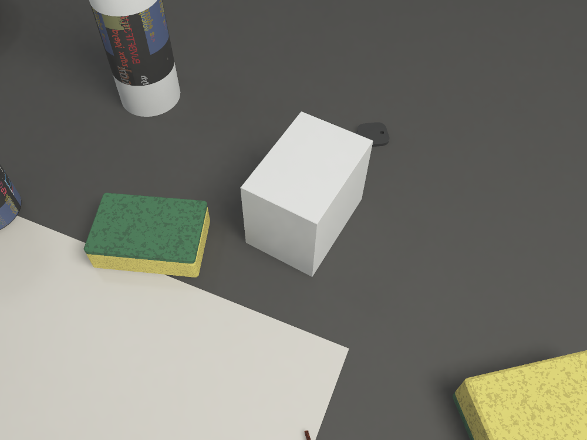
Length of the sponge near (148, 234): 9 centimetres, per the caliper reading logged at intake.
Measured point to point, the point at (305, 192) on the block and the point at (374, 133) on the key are 15.8 centimetres apart.
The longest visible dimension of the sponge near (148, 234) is 9 centimetres.
